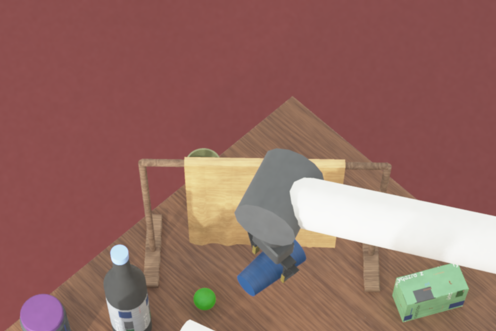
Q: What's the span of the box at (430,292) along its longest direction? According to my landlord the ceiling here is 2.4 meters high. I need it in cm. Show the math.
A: Depth ≈ 236.9 cm
Opposite edges: (394, 301), (465, 282)
Size in pixels = √((465 − 394)² + (301 − 282)²) = 73 px
Focal length ≈ 1250 px
Physical size = depth × size in pixels ÷ focal length = 236.9 × 73 ÷ 1250 = 13.8 cm
